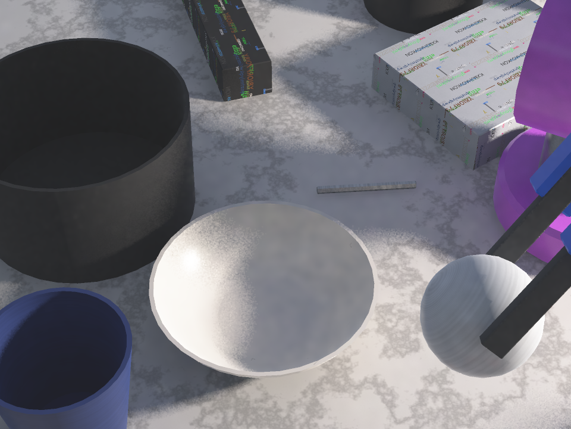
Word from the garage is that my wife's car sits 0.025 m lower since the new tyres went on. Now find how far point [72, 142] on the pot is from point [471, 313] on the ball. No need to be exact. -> 0.49 m
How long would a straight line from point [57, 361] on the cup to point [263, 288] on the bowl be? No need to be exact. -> 0.16 m
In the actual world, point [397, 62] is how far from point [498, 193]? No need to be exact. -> 0.16 m
